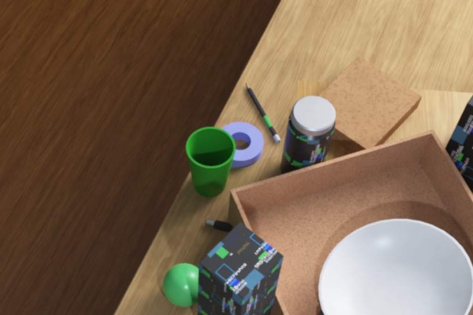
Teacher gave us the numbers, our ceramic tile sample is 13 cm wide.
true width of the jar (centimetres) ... 6
